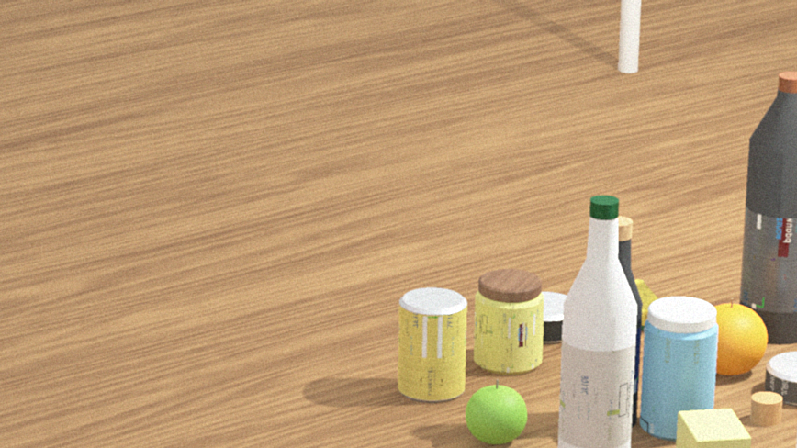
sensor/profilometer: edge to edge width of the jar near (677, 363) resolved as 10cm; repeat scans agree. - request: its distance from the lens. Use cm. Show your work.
Real size = 10.0 cm (from the question)
Edges: (643, 367), (714, 370)
Size in pixels = √((714 − 643)² + (370 − 367)²) = 71 px
Focal length ≈ 3310 px
Distance from the camera = focal length × real size / size in pixels = 3310 × 10.0 / 71 = 466.2 cm
